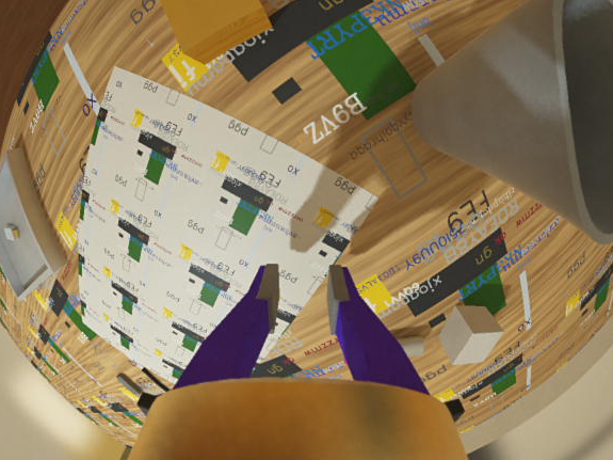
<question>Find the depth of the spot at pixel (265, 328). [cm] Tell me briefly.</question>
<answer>Roughly 10.9 cm.</answer>
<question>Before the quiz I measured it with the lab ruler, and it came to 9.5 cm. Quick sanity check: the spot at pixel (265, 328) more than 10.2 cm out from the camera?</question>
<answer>no</answer>
